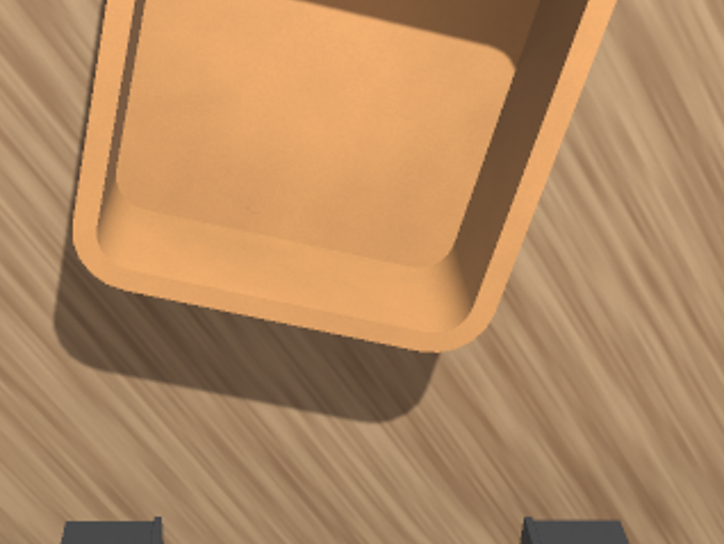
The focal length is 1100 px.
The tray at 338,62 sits 0.29 metres from the camera.
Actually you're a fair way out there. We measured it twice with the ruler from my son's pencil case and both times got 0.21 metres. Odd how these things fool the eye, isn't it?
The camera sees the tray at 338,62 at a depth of 0.21 metres.
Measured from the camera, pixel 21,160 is 0.22 metres away.
